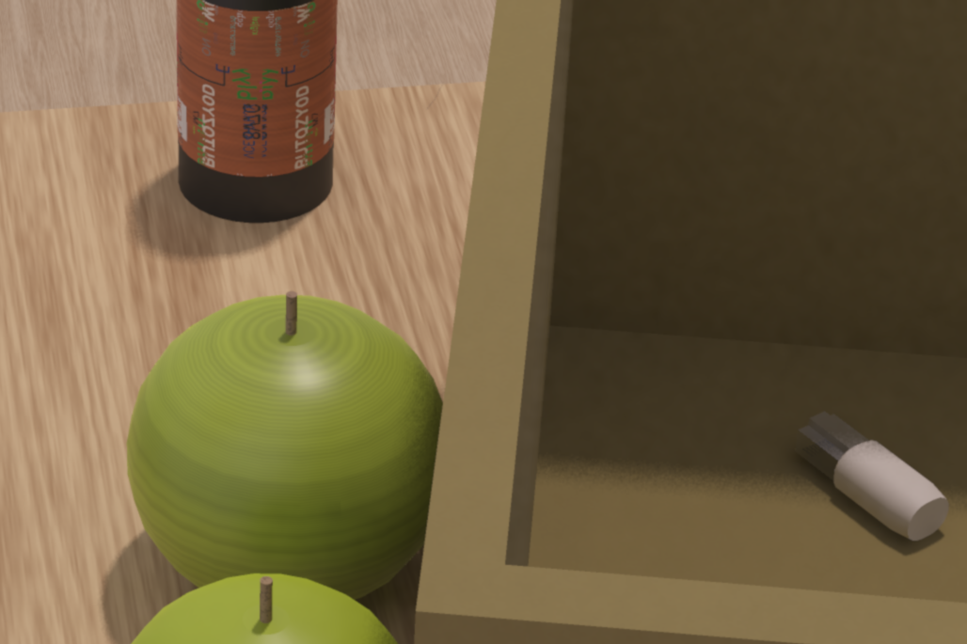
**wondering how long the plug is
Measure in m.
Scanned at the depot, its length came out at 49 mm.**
0.049 meters.

